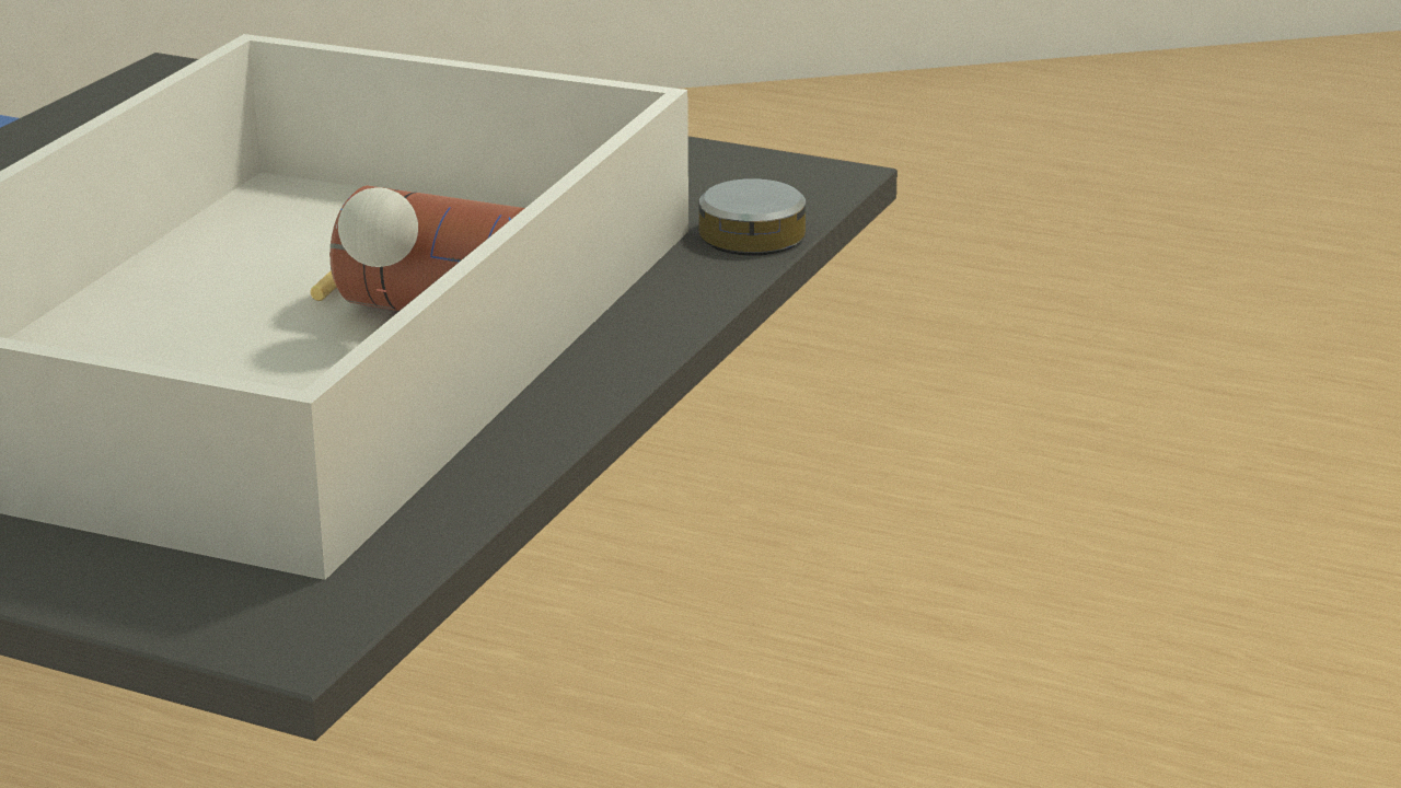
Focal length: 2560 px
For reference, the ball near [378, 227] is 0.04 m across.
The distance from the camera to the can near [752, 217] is 1.44 m.
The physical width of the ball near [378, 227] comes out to 0.04 m.
